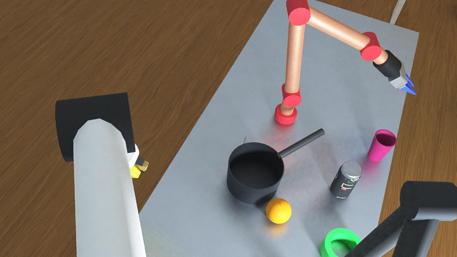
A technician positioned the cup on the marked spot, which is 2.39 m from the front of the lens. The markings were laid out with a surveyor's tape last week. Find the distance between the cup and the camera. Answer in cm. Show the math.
Depth ≈ 239.0 cm, as given
So the depth is 239.0 cm.
